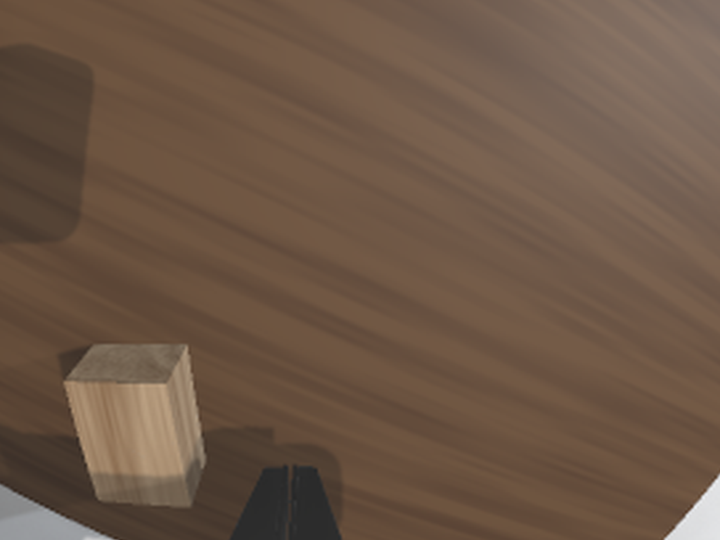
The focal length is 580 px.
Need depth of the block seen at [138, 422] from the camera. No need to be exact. 12 cm.
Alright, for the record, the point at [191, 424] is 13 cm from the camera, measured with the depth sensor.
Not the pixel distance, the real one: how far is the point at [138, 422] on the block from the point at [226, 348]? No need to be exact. 3 cm.
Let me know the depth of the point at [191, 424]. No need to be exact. 13 cm.
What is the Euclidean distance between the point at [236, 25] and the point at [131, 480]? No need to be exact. 10 cm.
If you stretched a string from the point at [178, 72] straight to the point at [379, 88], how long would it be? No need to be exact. 4 cm.
